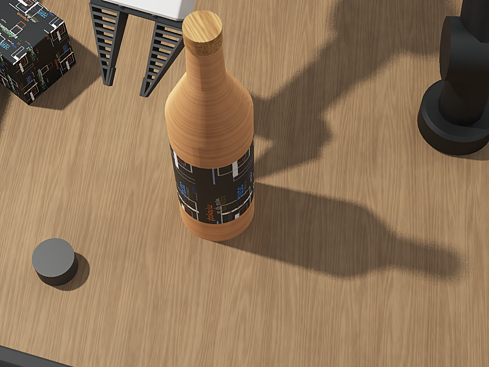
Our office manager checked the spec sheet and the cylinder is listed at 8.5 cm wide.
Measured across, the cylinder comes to 8.5 cm.
